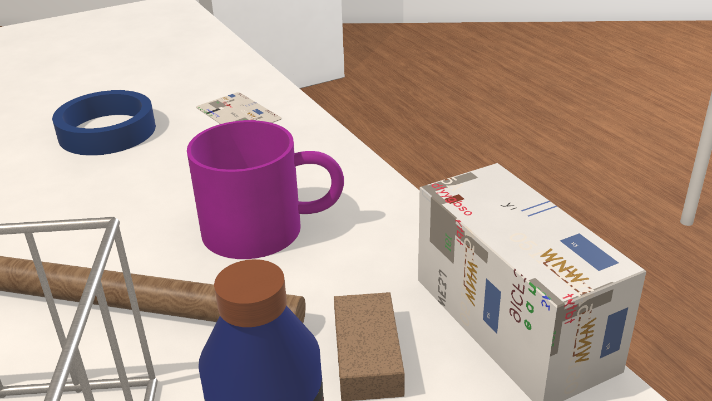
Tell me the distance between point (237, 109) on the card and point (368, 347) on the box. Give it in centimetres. 40.1
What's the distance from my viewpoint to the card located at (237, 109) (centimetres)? 80.1
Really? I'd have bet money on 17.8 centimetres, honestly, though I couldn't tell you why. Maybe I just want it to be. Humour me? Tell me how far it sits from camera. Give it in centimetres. 80.1
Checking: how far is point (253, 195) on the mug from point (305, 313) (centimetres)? 9.4
